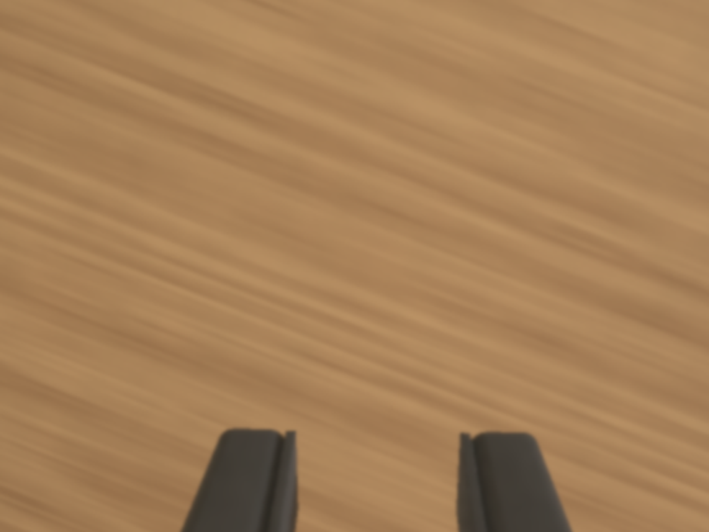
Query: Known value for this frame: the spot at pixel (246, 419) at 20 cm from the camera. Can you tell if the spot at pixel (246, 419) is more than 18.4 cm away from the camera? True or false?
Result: true
